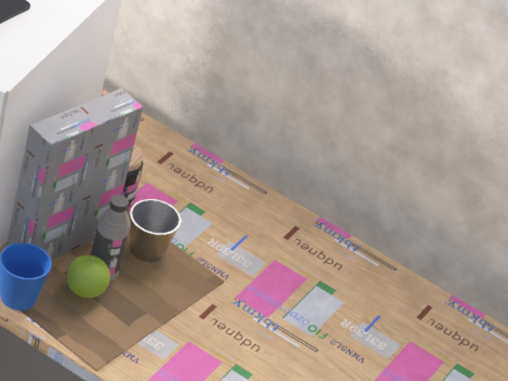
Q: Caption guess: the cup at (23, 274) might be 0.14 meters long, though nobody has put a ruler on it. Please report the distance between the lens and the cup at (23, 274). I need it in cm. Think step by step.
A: True span ≈ 11.0 cm
Edge pixels: (25, 242), (25, 309)
Span in the image = 309 − 242 = 67 px
Focal length ≈ 2010 px
Distance = focal length × true span / span in the image = 2010 × 11.0 / 67 = 330.0 cm
